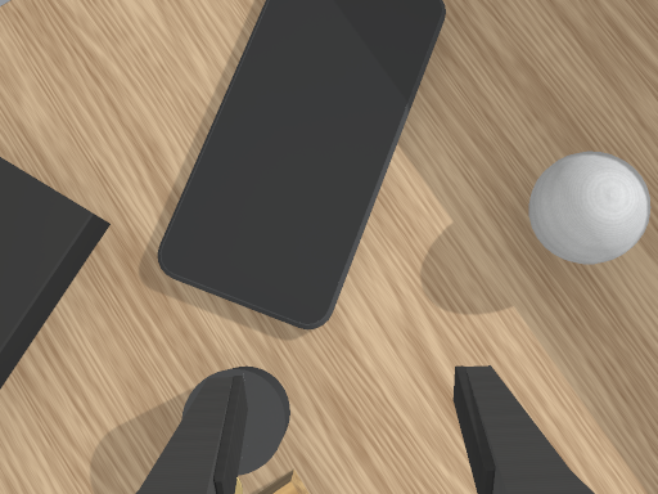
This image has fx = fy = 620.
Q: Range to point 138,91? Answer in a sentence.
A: The depth is 0.266 metres.
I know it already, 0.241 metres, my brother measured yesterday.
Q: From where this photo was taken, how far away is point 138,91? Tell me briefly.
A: 0.241 metres, going by the figure you gave.
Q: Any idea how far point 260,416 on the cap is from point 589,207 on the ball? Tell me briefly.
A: 0.123 metres
